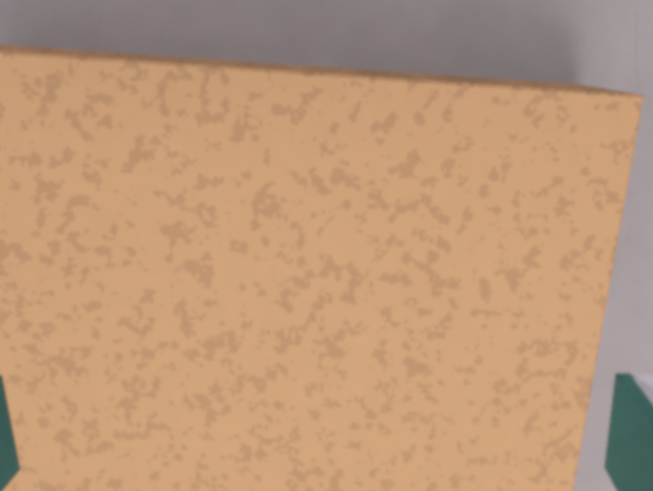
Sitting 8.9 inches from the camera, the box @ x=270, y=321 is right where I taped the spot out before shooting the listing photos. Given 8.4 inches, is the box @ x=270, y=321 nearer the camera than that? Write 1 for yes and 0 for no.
0

